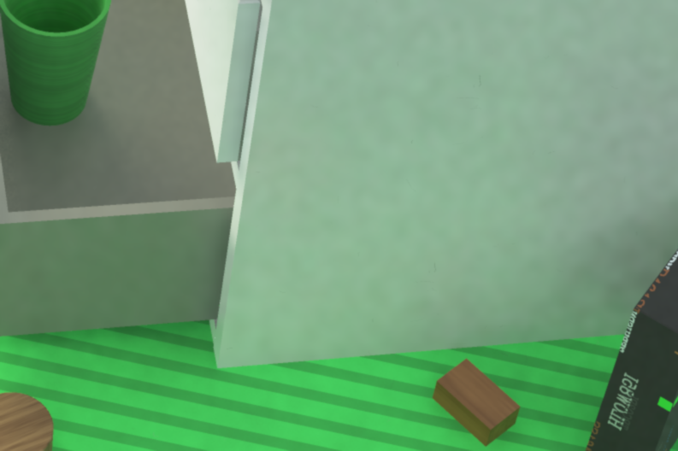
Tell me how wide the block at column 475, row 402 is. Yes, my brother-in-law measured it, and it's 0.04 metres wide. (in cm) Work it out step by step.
Actual span = 4.0 cm (your figure)
There's nothing to calculate: the width is 4.0 cm.
